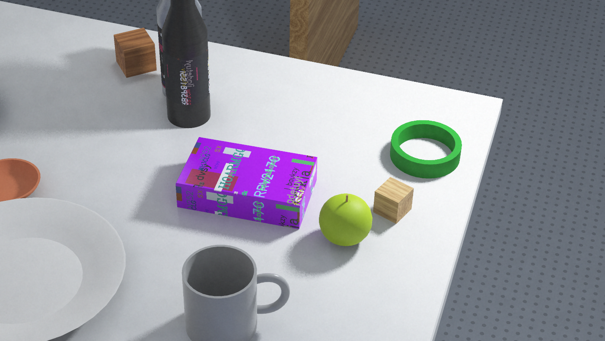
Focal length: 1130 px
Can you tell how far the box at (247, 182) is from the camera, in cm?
140 cm.
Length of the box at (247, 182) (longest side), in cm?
16 cm.
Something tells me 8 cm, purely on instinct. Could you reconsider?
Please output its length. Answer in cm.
16 cm.
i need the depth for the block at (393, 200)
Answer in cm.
139 cm.
